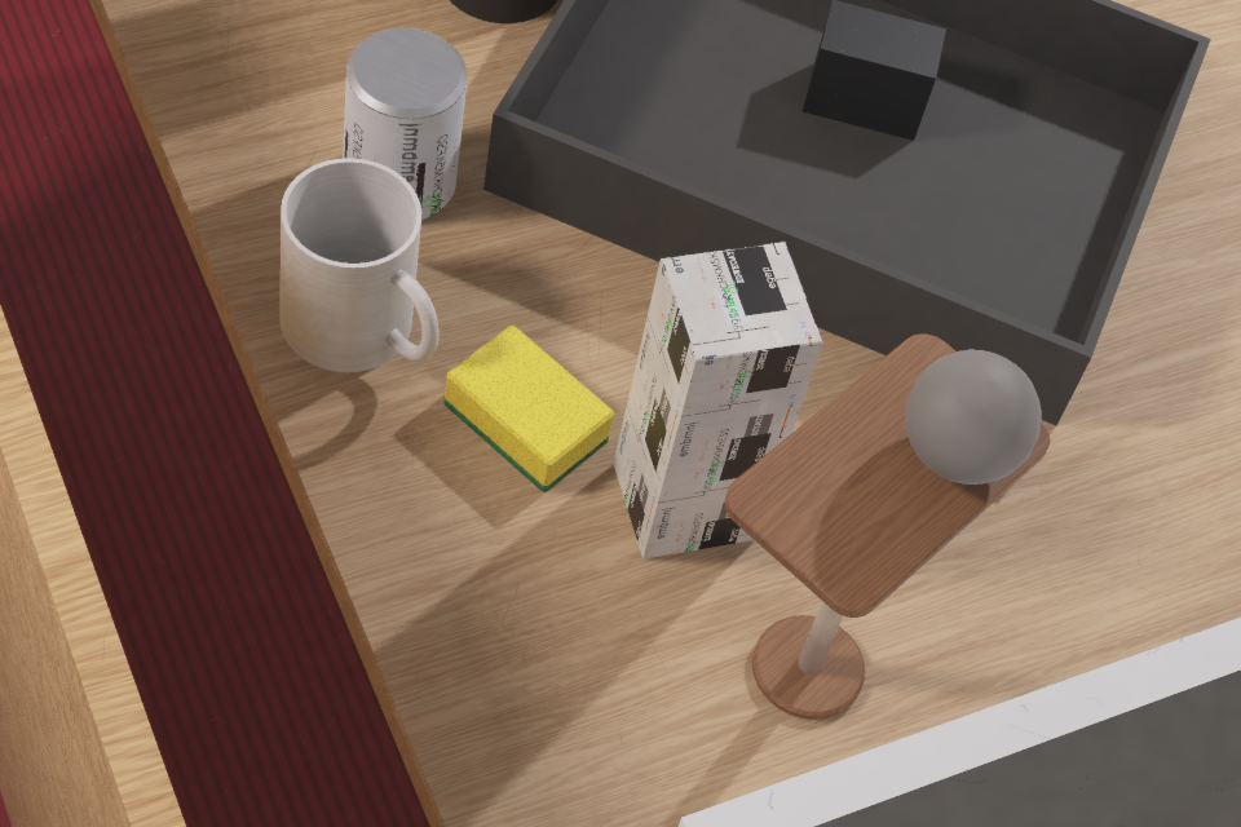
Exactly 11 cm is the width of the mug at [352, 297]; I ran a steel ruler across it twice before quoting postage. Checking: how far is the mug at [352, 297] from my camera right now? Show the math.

Physical span ≈ 11.0 cm (your figure)
Opposite edges: (281, 275), (417, 255)
Apparent span = √((417 − 281)² + (275 − 255)²) = 137 px
Focal length ≈ 2330 px
Depth = focal length × physical span ÷ apparent span = 2330 × 11.0 ÷ 137 = 187.1 cm
